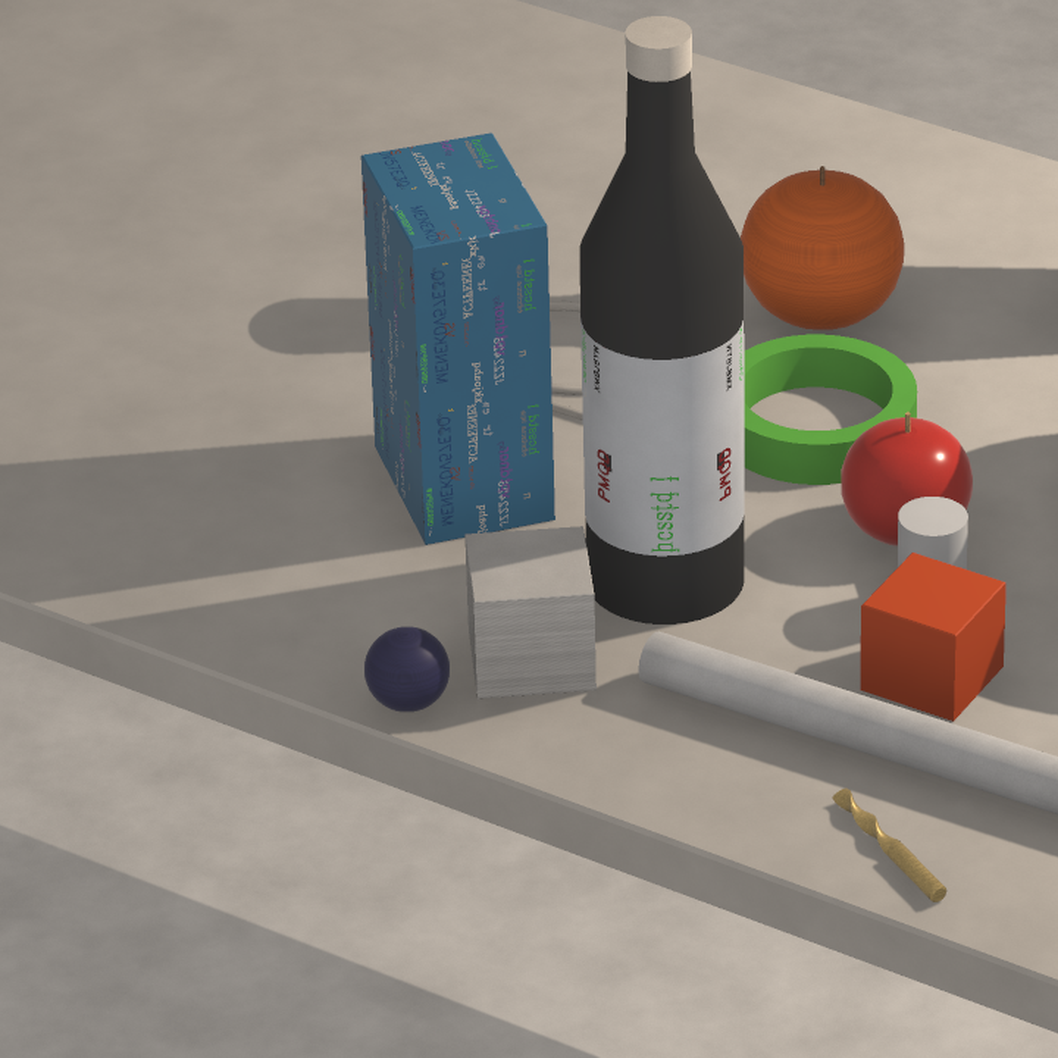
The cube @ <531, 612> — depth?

Roughly 255 cm from the viewpoint.

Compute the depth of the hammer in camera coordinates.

It's roughly 250 cm from the lens.

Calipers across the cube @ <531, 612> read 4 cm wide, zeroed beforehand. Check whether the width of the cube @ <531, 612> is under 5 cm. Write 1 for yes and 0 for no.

1

